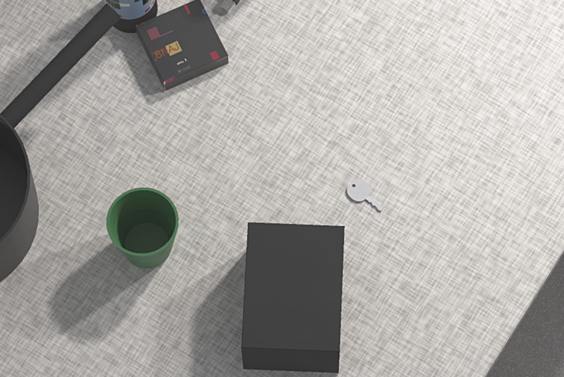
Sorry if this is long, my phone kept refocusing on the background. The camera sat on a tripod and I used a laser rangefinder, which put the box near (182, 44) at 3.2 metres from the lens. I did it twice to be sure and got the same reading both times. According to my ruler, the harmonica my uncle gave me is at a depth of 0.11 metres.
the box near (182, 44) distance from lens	3.2 metres
